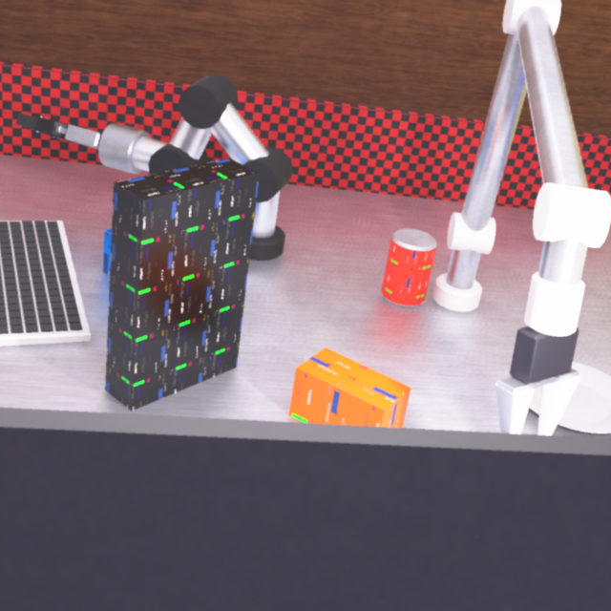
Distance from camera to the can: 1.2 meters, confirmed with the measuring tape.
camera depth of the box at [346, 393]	0.9 meters.
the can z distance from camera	1.2 meters.
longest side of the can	0.1 meters.
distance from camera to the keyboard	1.1 meters.
